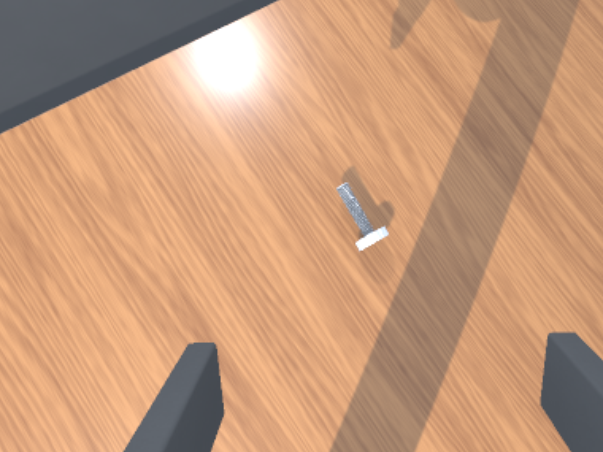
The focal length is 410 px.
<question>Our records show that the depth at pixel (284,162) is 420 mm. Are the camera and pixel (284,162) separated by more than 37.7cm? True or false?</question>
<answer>true</answer>
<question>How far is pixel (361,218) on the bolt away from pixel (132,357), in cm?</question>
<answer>23.7</answer>
